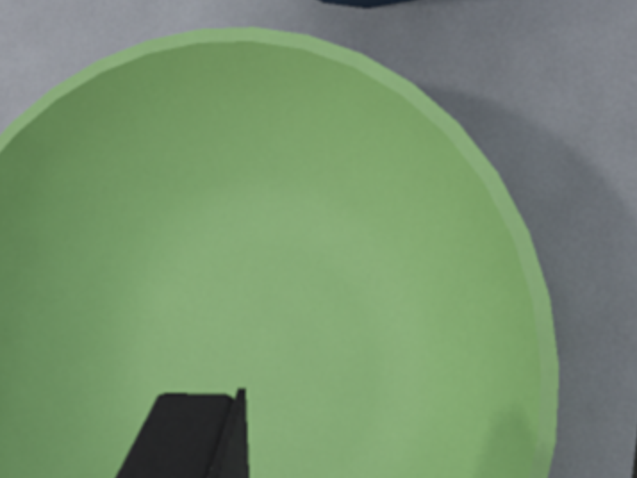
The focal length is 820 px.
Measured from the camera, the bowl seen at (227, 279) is 19.8 cm away.
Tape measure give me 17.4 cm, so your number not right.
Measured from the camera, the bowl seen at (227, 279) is 17.4 cm away.
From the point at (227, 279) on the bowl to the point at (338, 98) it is 4.7 cm.
